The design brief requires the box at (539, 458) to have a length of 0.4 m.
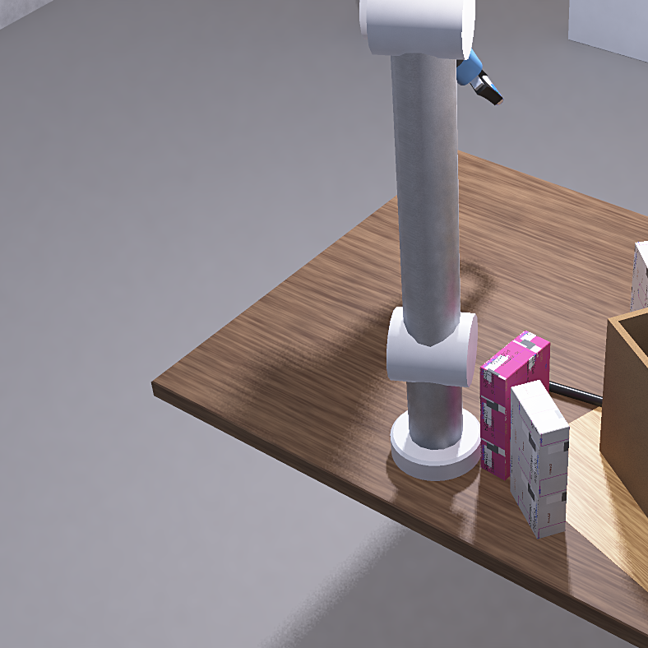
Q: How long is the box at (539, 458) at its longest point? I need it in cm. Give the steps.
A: Depth ~ 165.6 cm
Edges: (538, 538), (540, 381)
Apparent size = sqrt((540 - 538)**2 + (538 - 381)**2) = 157 px
Focal length ~ 1380 px
Real size = depth * apparent size / focal length = 165.6 * 157 / 1380 = 18.8 cm
